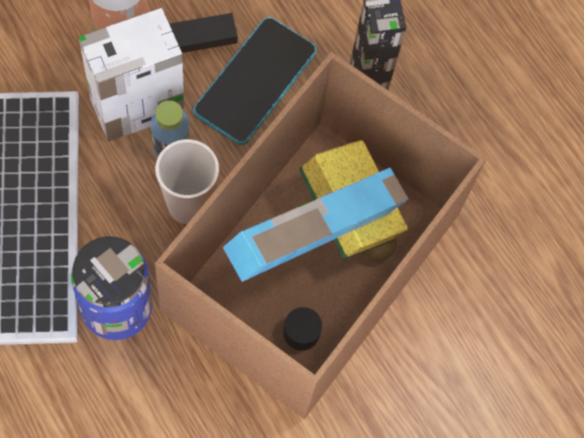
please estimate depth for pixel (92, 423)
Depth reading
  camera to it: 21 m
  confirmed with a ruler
About 1.46 m, going by the photo. Is 21 m a typo?
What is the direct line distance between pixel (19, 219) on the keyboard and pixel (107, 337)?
0.17 m
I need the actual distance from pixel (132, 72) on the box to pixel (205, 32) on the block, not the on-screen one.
0.2 m
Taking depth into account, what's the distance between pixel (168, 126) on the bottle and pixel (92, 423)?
0.33 m
